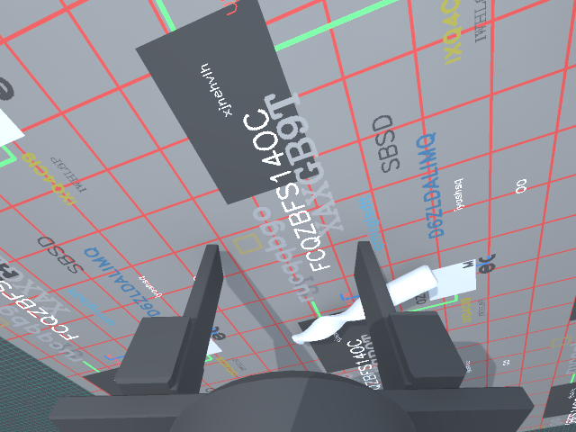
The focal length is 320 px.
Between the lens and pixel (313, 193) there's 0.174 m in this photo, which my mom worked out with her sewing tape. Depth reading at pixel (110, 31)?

Around 0.126 m

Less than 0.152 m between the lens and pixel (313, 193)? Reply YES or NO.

NO

